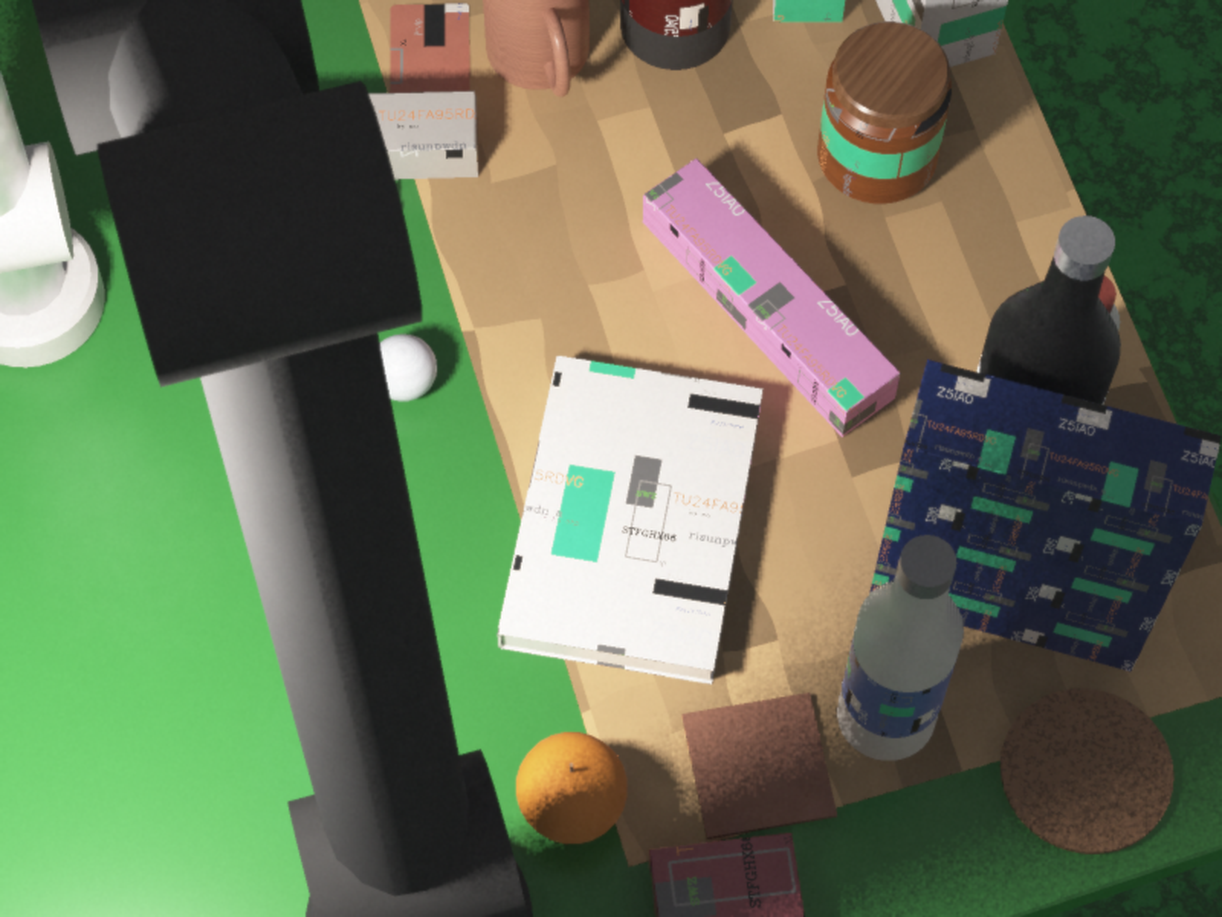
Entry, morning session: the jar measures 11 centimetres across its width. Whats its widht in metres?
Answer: 0.11
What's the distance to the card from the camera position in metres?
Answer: 2.6
